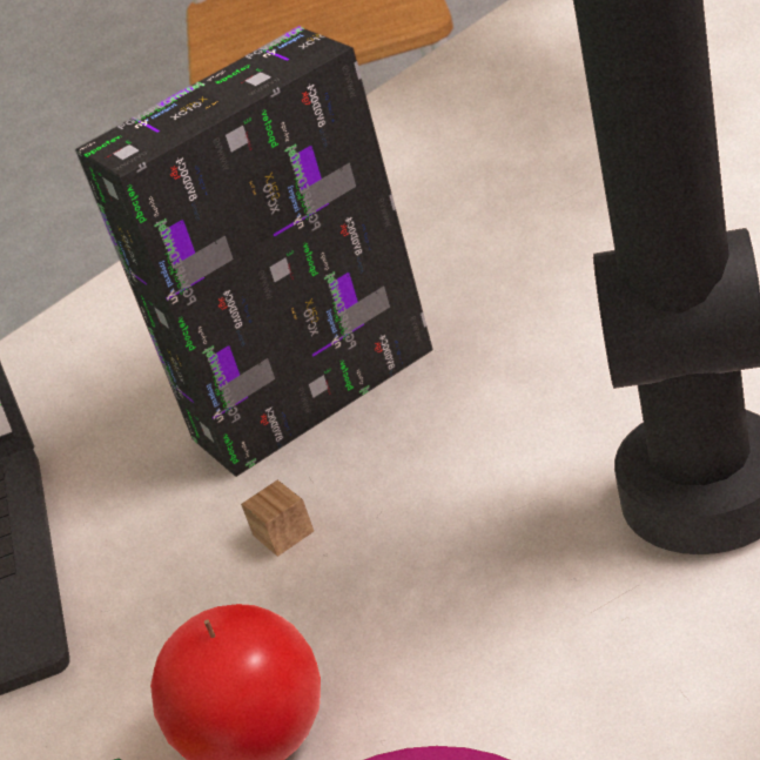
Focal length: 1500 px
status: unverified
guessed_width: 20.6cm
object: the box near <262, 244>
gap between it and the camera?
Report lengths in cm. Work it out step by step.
Physical size ≈ 16.5 cm
Opposite edges: (137, 304), (393, 200)
Size in pixels = √((393 - 137)² + (304 - 200)²) = 276 px
Distance from the camera = focal length × physical size / size in pixels = 1500 × 16.5 / 276 = 89.7 cm
